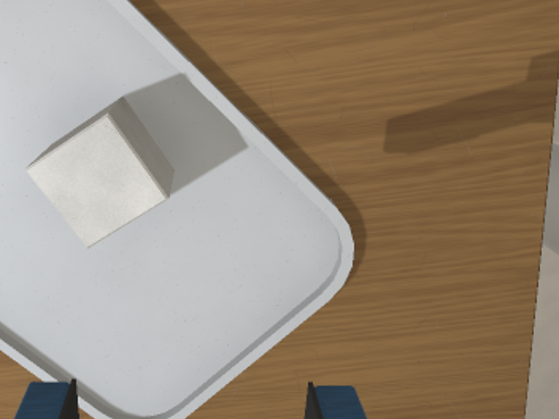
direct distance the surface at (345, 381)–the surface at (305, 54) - 21.4 cm
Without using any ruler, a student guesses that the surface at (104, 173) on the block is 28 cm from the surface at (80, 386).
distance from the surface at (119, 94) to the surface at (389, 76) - 14.4 cm
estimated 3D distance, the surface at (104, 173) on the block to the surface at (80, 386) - 17.5 cm
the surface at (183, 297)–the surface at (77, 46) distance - 15.8 cm
